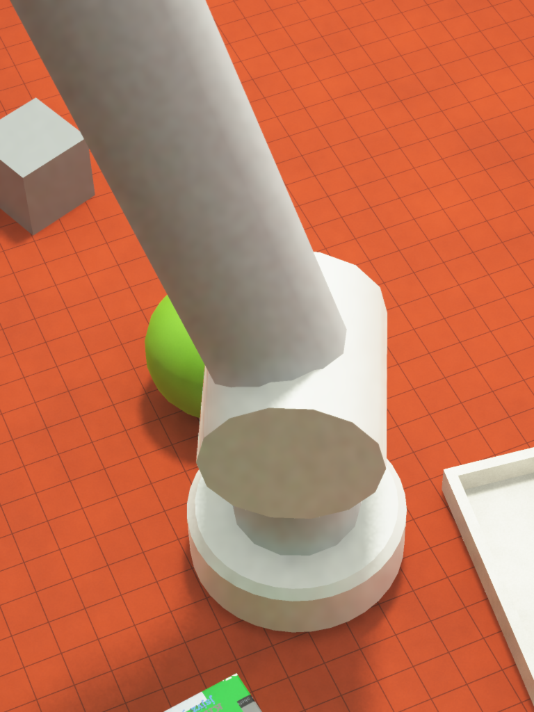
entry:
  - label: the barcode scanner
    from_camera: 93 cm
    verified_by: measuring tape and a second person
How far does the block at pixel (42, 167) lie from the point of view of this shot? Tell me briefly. Roughly 95.2 cm from the viewpoint.
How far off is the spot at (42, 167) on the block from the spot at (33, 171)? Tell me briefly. ~0.6 cm
